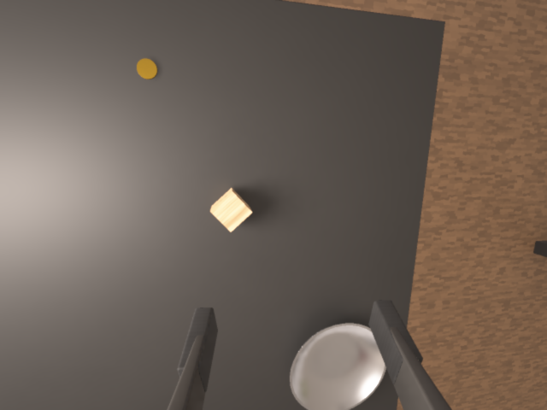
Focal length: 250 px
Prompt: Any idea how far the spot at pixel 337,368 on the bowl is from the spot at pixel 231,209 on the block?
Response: Around 274 millimetres

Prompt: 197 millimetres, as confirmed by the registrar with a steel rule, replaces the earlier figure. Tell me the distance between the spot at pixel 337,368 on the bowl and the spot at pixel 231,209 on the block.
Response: 197 millimetres

